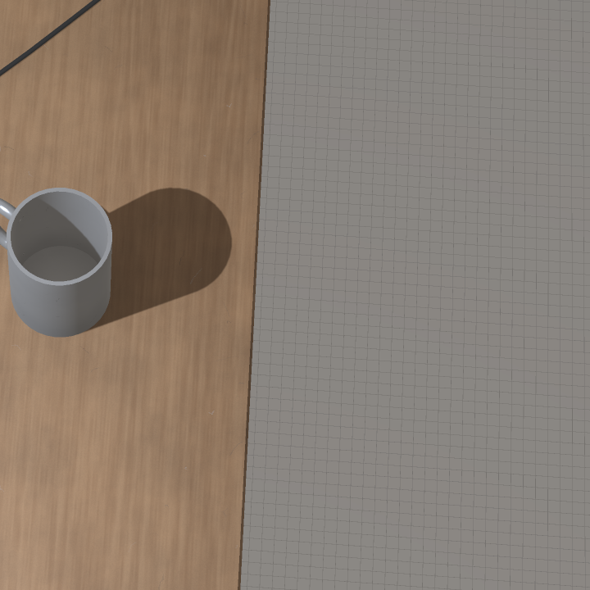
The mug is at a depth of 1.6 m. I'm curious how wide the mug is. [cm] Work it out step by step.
Distance from the camera ≈ 160.0 cm, as given
Edges: (9, 273), (111, 234)
Span in pixels = √((111 − 9)² + (273 − 234)²) = 109 px
Focal length ≈ 2290 px
Actual span = distance from the camera × span in pixels / focal length = 160.0 × 109 / 2290 = 7.6 cm
